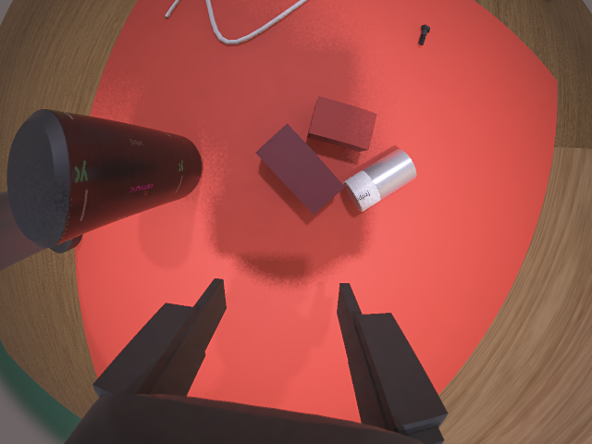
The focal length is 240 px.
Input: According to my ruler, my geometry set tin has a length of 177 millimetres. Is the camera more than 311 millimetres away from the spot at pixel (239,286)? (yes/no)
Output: No
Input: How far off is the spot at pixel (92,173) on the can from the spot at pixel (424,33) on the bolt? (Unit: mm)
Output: ~252 millimetres
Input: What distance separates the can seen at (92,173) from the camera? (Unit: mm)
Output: ~62 millimetres
